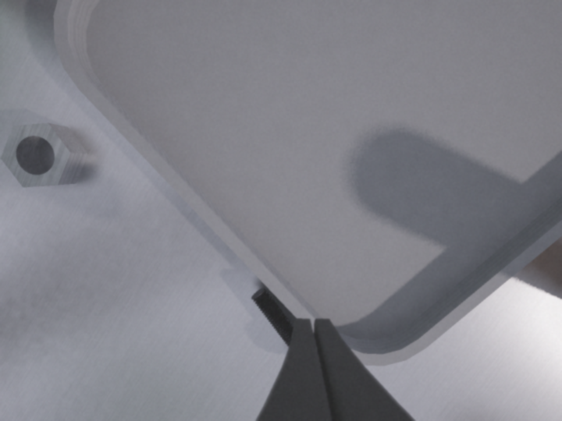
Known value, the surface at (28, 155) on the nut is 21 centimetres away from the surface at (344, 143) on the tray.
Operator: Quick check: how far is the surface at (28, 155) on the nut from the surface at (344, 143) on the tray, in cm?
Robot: 21
